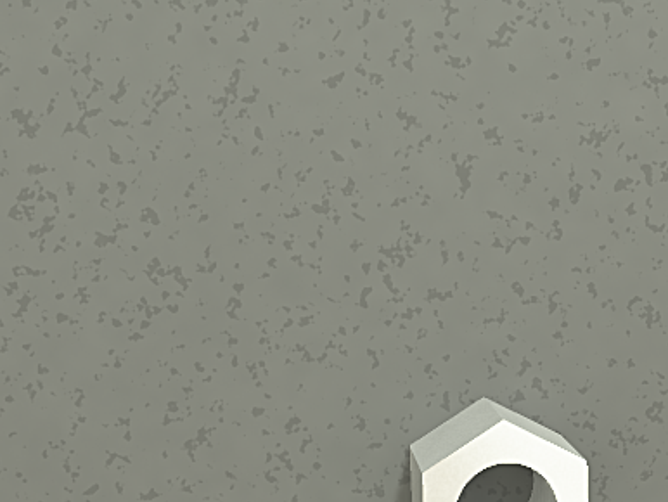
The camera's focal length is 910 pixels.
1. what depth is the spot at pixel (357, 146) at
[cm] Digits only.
22.1
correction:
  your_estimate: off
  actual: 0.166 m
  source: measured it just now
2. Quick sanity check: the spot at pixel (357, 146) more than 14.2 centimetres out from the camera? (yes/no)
yes
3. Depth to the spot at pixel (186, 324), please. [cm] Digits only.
16.7
